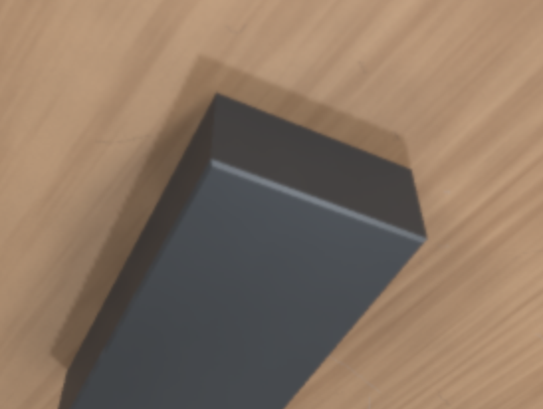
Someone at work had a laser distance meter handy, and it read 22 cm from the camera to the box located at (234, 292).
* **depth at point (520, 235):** 24.9 cm
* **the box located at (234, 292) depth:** 22 cm
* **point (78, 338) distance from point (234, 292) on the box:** 8.7 cm
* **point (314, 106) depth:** 21.5 cm
